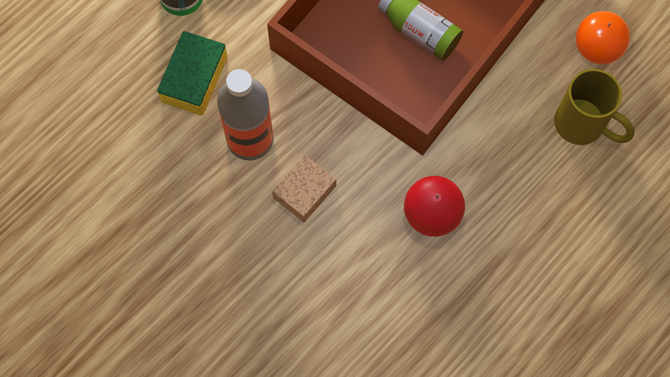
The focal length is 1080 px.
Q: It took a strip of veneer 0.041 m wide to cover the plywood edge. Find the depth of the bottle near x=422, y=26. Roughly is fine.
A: Approx. 1.5 m
